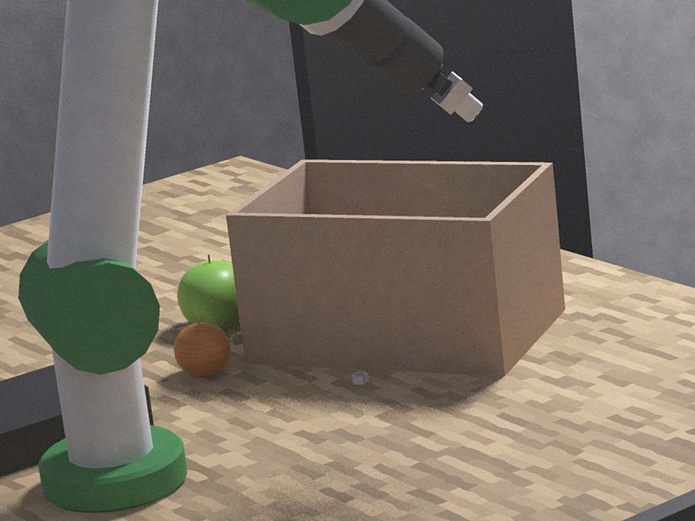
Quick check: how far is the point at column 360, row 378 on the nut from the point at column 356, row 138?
4.2 ft
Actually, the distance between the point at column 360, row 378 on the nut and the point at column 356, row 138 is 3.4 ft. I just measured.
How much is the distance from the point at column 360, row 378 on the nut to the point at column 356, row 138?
3.4 ft
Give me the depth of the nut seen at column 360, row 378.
7 ft
